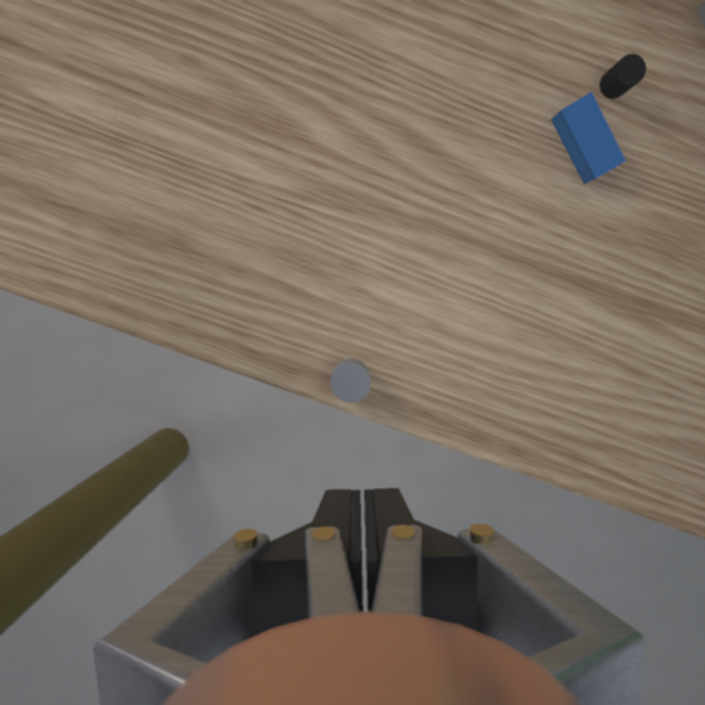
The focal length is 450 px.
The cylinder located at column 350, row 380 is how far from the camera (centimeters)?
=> 25.9 cm
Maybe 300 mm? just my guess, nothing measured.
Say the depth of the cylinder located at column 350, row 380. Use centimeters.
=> 25.9 cm
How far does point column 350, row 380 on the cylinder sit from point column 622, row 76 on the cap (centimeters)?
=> 22 cm
